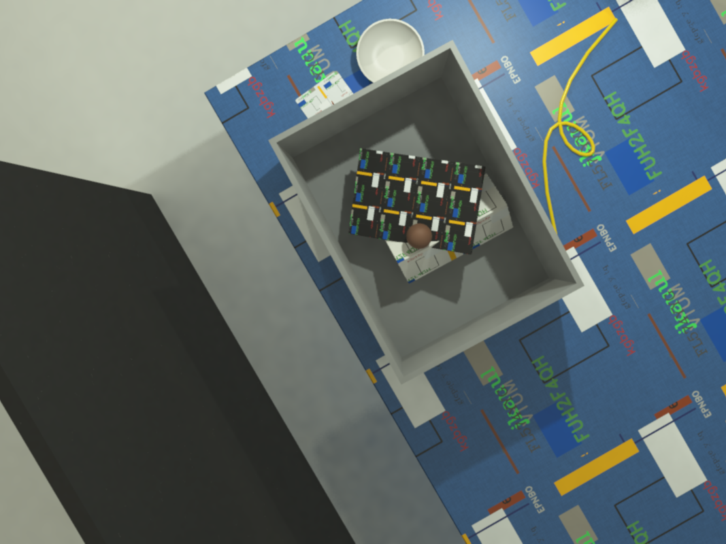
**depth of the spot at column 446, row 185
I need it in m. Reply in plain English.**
Close to 1.37 m.

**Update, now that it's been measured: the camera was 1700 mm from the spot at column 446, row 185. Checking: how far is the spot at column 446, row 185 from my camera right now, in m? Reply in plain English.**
You said it's 1.7 m.

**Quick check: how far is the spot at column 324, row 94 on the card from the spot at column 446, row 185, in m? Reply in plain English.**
Straight line: 0.34 m.

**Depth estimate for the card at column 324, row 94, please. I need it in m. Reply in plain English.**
That's 1.84 m.

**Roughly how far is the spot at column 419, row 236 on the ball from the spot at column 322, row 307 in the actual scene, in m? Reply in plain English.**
It comes to 0.98 m.

